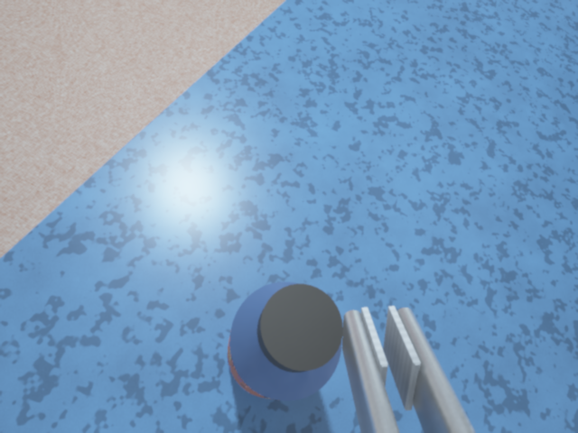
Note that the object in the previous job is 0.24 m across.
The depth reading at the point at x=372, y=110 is 0.32 m.
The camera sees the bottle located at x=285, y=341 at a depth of 0.12 m.
